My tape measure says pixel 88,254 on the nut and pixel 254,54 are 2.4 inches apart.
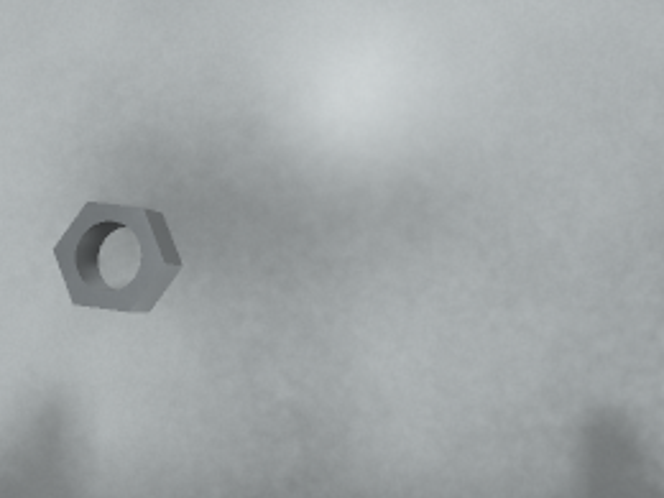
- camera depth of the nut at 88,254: 9.7 inches
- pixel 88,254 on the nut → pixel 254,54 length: 2.4 inches
